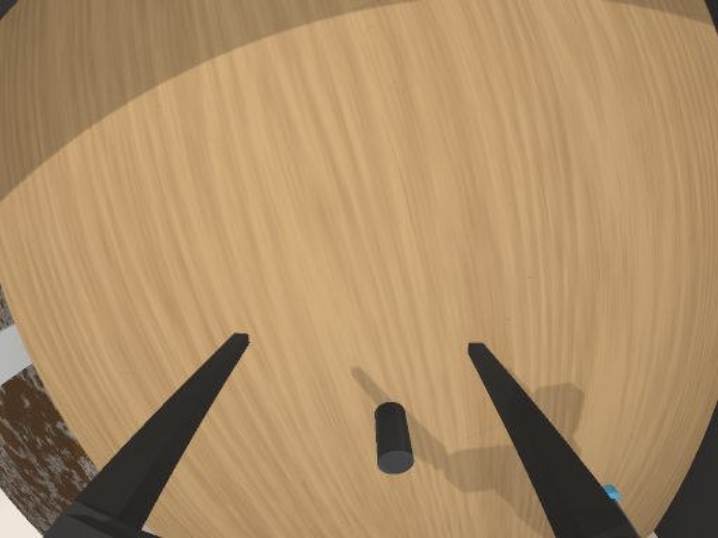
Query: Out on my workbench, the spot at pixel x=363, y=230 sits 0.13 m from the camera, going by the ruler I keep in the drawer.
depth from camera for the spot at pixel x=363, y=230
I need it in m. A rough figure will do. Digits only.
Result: 0.13
